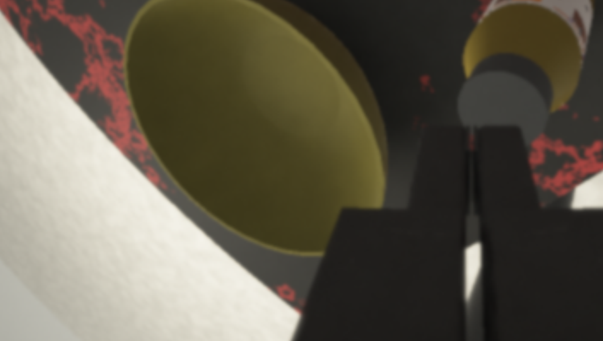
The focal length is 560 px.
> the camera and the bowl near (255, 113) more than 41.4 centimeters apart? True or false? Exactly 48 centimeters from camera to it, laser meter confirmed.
True
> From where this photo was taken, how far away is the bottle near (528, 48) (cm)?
21.3 centimeters
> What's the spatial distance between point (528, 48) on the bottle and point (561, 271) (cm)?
14.2 centimeters
